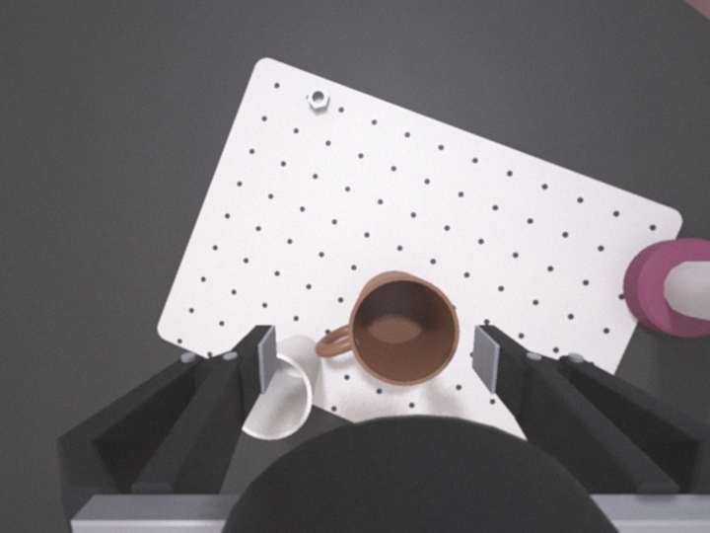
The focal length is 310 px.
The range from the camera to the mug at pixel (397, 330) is 12.3 inches.
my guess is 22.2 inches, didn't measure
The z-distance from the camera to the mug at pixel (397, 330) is 12.3 inches.
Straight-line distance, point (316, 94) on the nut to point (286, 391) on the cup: 11.6 inches.
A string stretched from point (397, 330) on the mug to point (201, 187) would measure 10 inches.
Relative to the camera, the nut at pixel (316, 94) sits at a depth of 12.2 inches.
